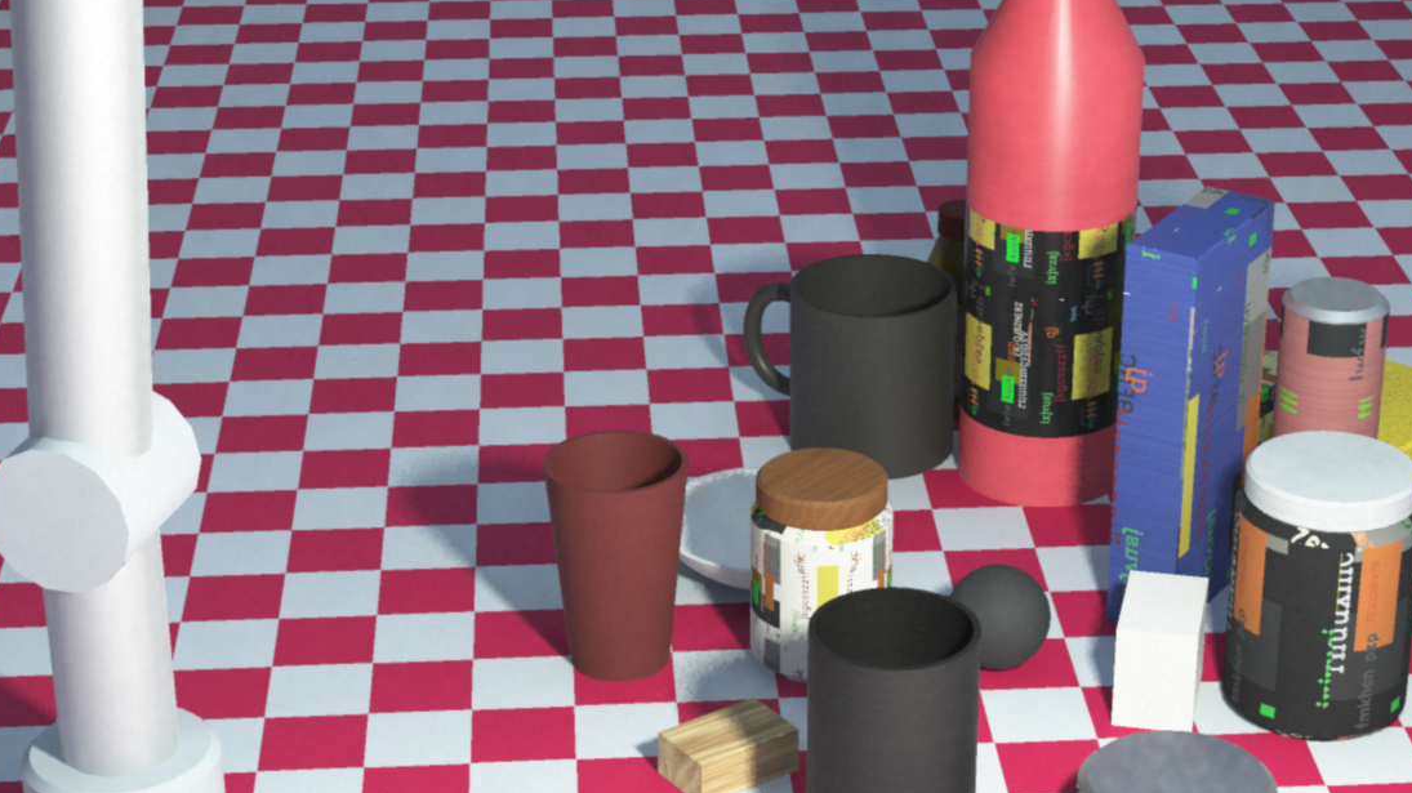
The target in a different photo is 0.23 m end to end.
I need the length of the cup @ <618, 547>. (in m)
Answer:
0.12
